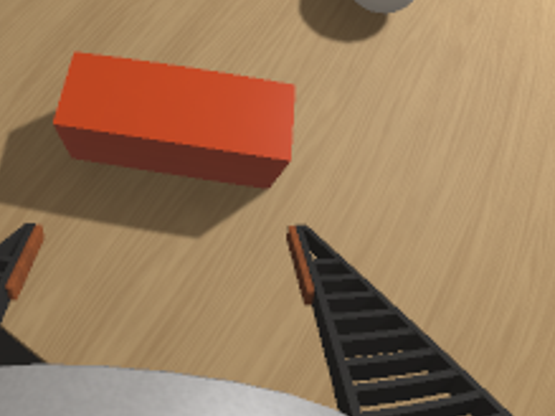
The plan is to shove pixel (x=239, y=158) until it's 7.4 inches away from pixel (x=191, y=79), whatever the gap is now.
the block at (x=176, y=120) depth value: 9.4 inches
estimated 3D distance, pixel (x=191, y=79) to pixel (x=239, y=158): 2.1 inches
